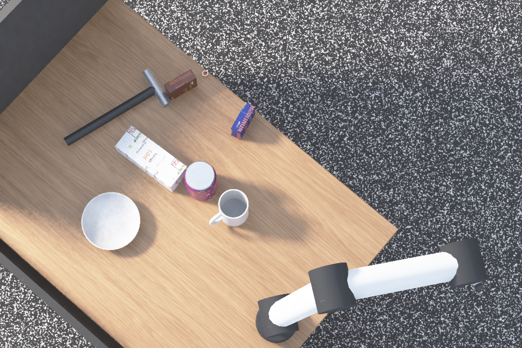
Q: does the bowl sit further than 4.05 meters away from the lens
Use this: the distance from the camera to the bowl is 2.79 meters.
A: no
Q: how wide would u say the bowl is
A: 0.15 meters
